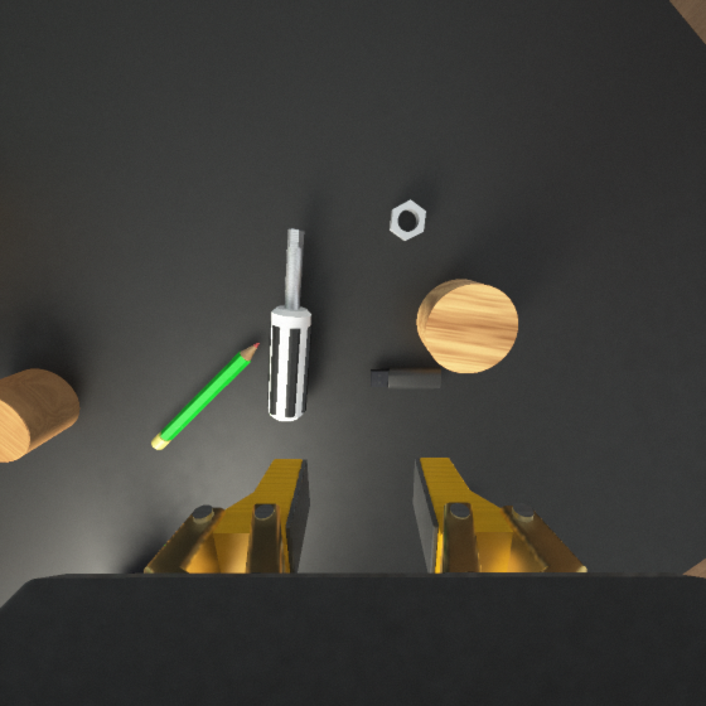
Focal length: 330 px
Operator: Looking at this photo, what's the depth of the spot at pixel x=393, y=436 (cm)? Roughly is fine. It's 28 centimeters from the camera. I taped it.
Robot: Relative to the camera, the spot at pixel x=393, y=436 sits at a depth of 28 centimeters.
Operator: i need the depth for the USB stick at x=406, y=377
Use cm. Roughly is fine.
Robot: The USB stick at x=406, y=377 has a depth from the camera of 25 centimeters.
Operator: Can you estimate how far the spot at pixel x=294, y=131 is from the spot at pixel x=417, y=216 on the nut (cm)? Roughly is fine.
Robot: The distance from the spot at pixel x=417, y=216 on the nut to the spot at pixel x=294, y=131 is 10 centimeters.
